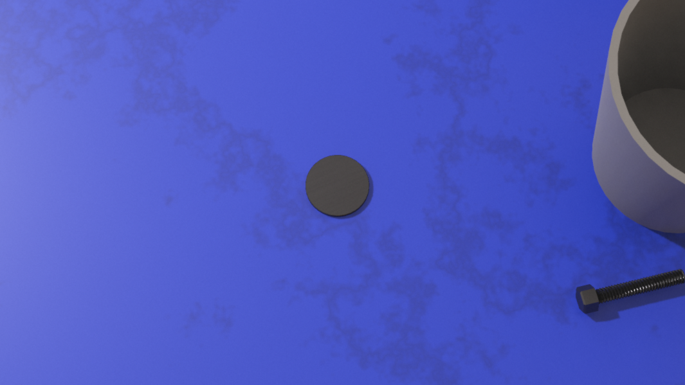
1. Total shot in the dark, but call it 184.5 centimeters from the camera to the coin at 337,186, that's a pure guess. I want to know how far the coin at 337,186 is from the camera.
42.8 centimeters
